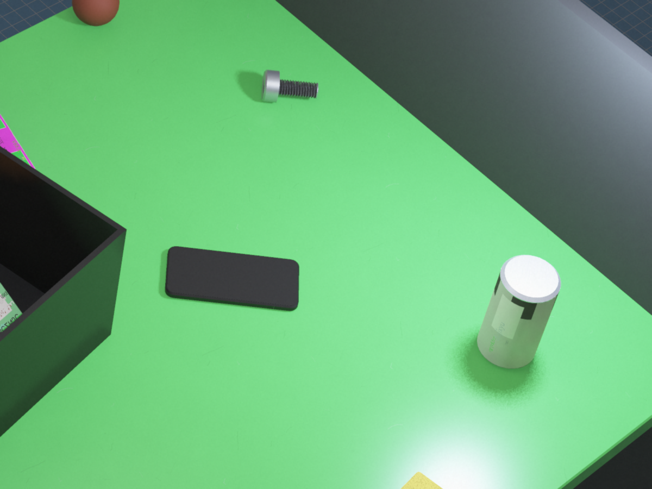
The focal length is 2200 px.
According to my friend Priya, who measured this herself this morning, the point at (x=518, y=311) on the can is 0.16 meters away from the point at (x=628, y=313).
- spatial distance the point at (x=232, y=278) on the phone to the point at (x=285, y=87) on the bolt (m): 0.23
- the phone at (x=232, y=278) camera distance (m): 1.83
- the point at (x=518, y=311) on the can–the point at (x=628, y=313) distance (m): 0.16
